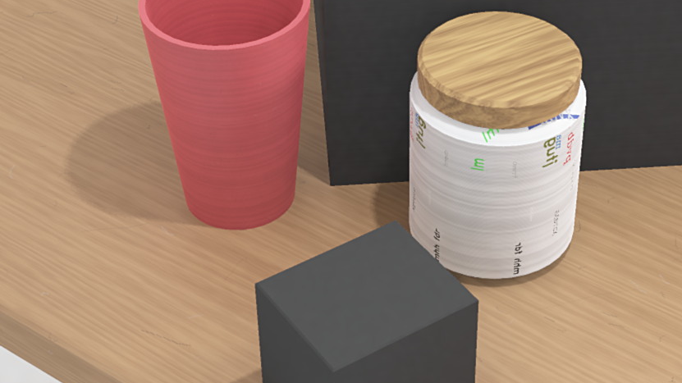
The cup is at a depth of 0.67 metres.
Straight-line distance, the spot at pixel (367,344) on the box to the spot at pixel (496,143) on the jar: 0.11 metres.
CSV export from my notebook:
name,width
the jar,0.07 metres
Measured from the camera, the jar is 0.61 metres away.
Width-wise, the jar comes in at 0.07 metres.
